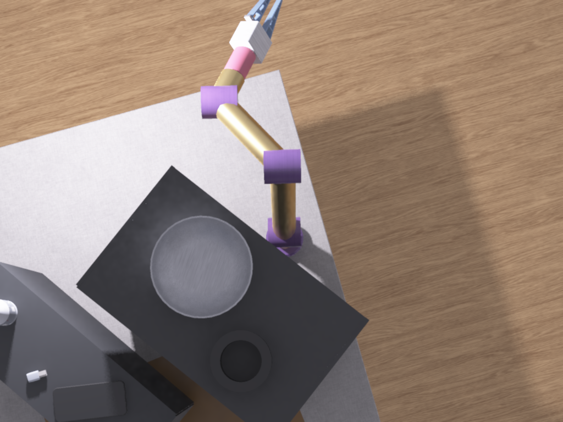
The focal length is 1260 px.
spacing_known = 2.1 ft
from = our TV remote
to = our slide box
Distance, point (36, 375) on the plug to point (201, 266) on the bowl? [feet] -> 1.5
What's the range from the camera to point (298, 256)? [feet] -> 10.1
